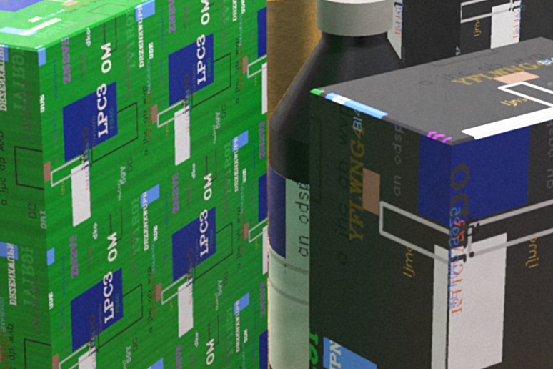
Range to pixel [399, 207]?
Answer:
about 573 mm
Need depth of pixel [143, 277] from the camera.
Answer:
about 657 mm
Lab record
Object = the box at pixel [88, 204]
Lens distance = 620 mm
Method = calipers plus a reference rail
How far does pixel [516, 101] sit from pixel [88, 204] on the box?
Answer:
about 143 mm
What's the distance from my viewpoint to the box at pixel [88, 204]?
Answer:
620 mm
